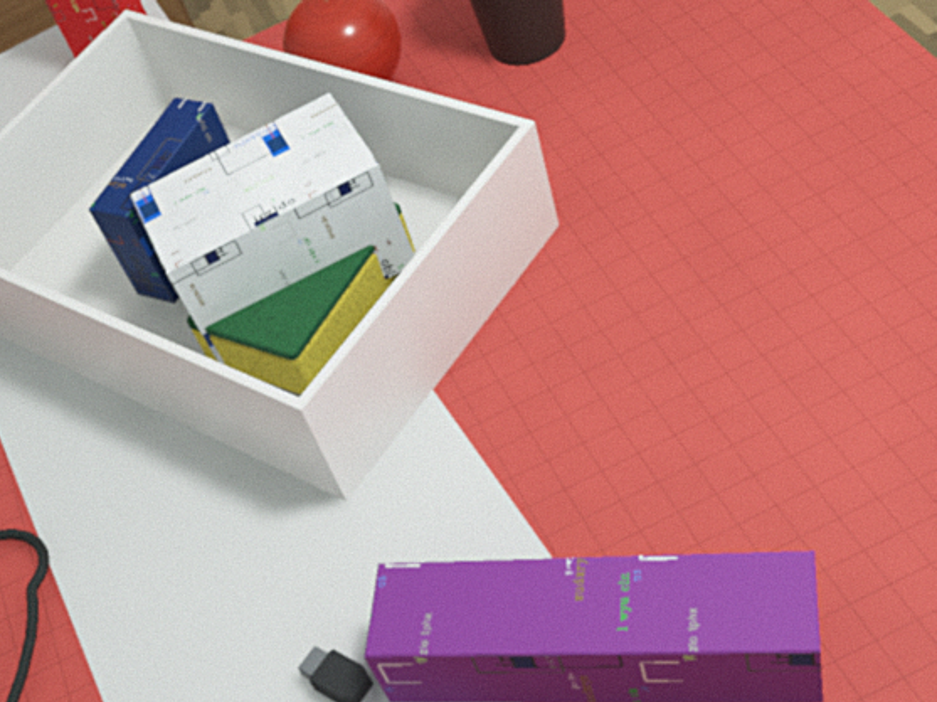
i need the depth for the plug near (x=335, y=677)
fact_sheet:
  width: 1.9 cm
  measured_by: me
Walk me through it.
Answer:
Actual span = 1.9 cm (from the question)
Edges: (324, 694), (347, 656)
Span in the image = √((347 - 324)² + (694 - 656)²) = 44 px
Focal length ≈ 1450 px
Depth = focal length × actual span / span in the image = 1450 × 1.9 / 44 = 62.6 cm
